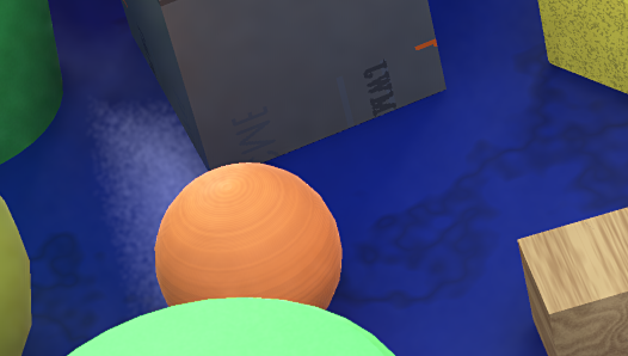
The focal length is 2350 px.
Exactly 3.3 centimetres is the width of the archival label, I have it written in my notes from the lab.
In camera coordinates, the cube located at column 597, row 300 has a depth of 49.9 centimetres.
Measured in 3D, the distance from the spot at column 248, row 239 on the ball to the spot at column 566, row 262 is 6.9 centimetres.
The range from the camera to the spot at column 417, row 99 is 60 centimetres.
